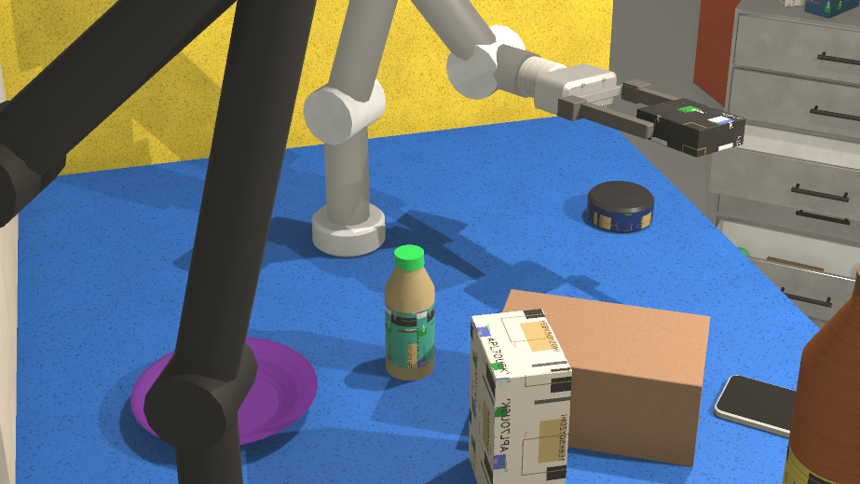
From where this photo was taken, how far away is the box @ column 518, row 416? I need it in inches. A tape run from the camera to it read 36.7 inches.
36.7 inches

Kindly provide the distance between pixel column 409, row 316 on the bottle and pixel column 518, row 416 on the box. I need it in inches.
8.2 inches

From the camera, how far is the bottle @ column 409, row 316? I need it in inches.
43.9 inches

